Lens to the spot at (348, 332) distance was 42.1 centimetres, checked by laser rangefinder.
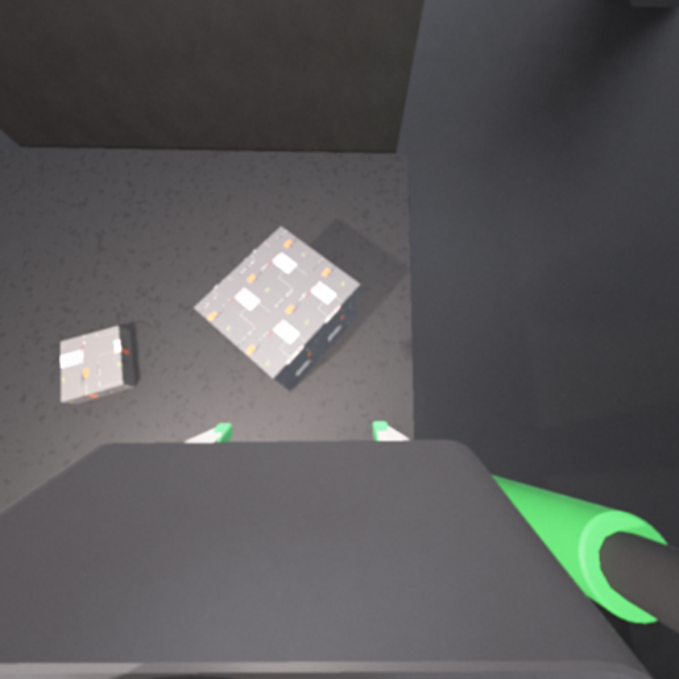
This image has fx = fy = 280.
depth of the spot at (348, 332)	42.1 centimetres.
